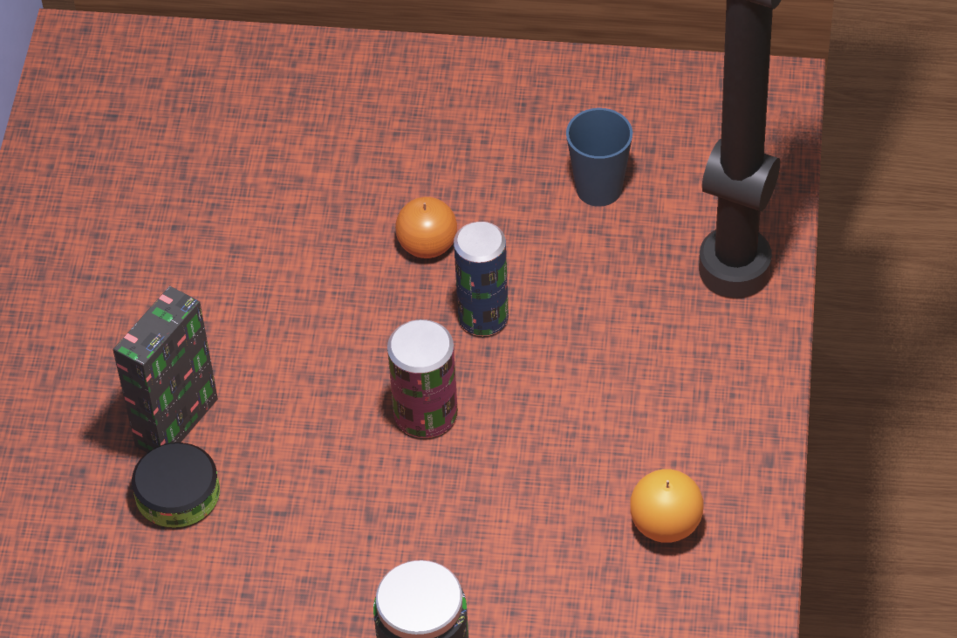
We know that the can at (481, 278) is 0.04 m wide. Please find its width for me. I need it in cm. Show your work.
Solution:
Physical span = 4.0 cm (from the question)
There's nothing to calculate: the width is 4.0 cm.
